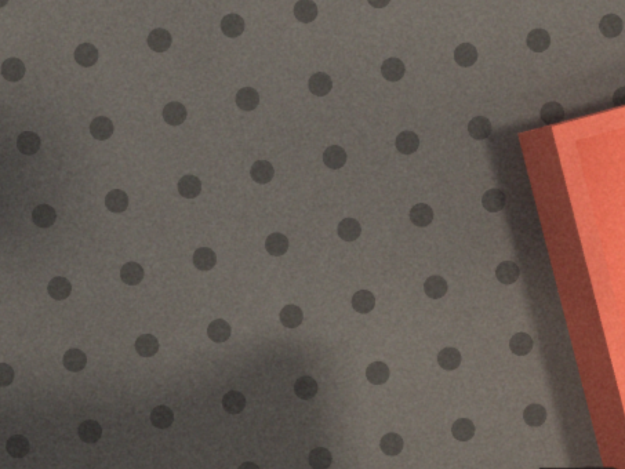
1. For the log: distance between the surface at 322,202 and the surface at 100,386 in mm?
It comes to 63 mm.
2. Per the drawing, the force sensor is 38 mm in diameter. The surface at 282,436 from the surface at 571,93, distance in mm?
About 98 mm, straight-line.
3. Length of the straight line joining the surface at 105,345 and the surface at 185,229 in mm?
Looks like 31 mm.
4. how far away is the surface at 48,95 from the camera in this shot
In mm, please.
About 157 mm from the camera.
